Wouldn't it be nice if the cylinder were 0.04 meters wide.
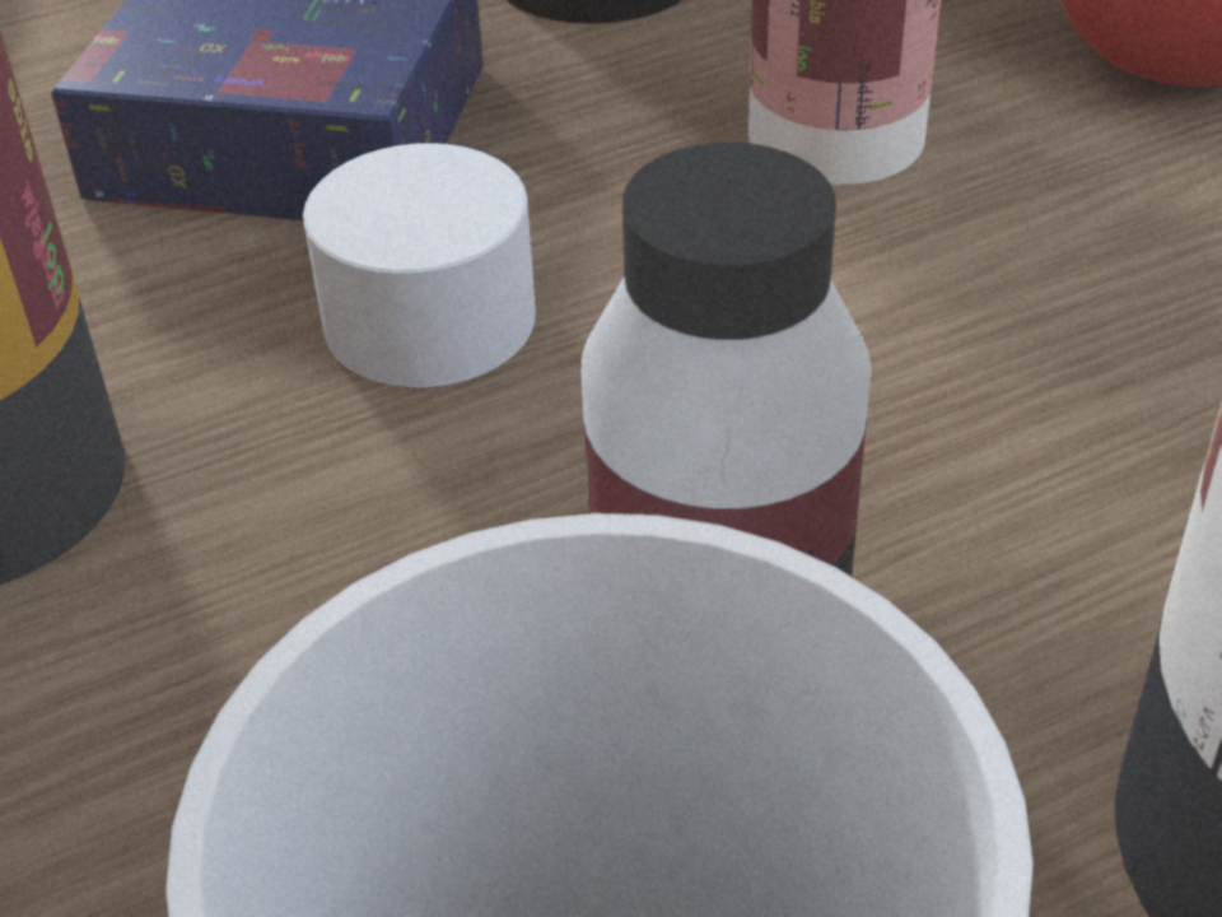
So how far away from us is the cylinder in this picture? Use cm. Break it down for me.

Physical size ≈ 4.5 cm
Endpoints: (314, 277), (530, 253)
Size in pixels = sqrt((530 - 314)^2 + (277 - 253)^2) = 217 px
Focal length ≈ 1750 px
Distance = focal length * physical size / size in pixels = 1750 * 4.5 / 217 = 36.3 cm
